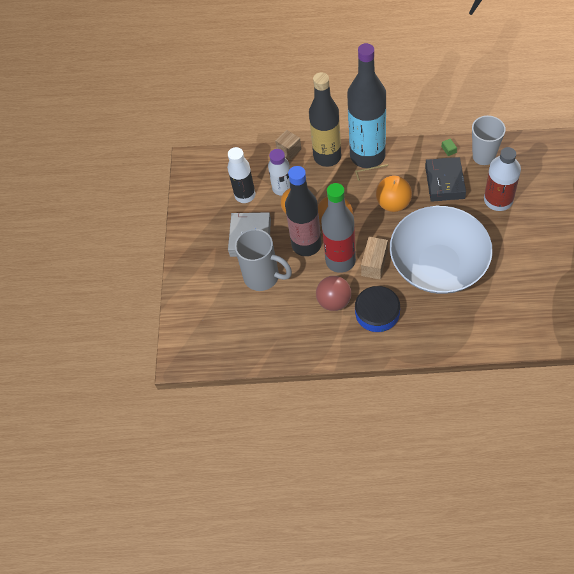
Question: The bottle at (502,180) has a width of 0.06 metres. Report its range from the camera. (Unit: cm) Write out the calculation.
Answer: Actual span: about 6.0 cm, as given
Endpoints: (487, 176), (517, 181)
Span in the image = sqrt((517 - 487)^2 + (181 - 176)^2) = 30 px
Focal length: about 830 px
Distance from the camera = focal length * actual span / span in the image = 830 * 6.0 / 30 = 166.0 cm
